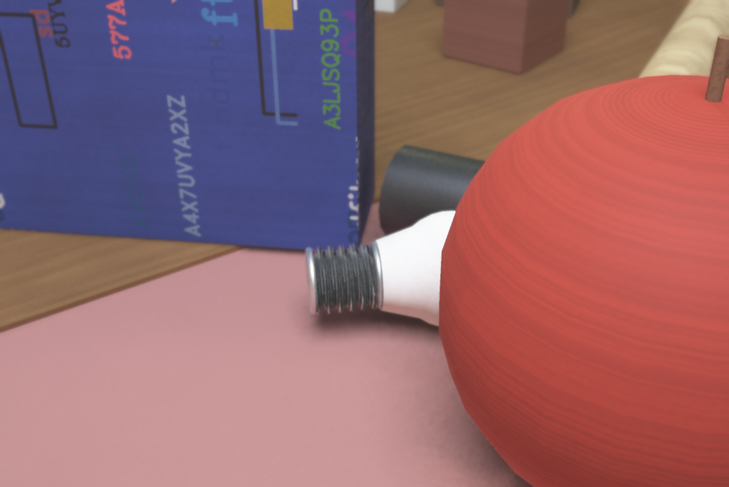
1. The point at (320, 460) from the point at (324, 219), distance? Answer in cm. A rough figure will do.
A string stretched from the point at (320, 460) to the point at (324, 219) would measure 8 centimeters.
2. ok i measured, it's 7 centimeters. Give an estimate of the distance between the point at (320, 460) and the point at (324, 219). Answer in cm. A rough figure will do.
Between the point at (320, 460) and the point at (324, 219), the distance is 7 centimeters.
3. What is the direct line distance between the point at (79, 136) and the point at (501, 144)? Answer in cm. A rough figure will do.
Measured in 3D, the distance from the point at (79, 136) to the point at (501, 144) is 11 centimeters.
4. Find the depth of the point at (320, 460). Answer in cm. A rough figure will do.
Measured from the camera, the point at (320, 460) is 16 centimeters away.
